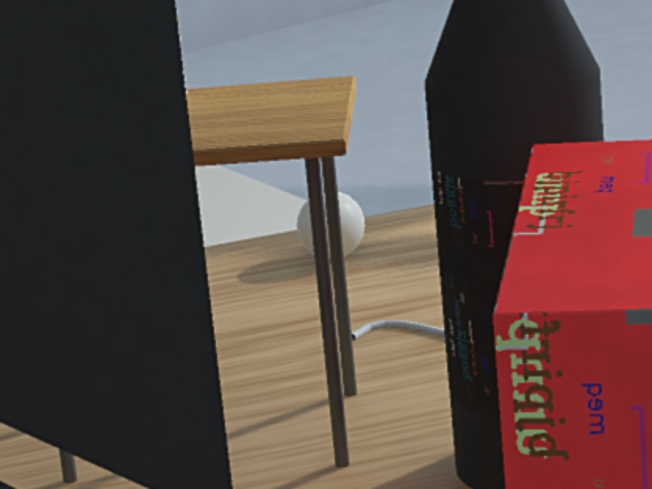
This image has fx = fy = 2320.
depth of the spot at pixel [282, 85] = 111.9 cm
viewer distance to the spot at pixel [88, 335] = 81.6 cm
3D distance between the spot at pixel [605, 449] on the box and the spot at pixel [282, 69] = 355 cm
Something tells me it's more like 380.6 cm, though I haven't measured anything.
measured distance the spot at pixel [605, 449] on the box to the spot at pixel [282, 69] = 355 cm
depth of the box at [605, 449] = 79.6 cm
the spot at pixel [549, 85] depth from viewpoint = 97.6 cm
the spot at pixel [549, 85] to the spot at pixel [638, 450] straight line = 22.9 cm
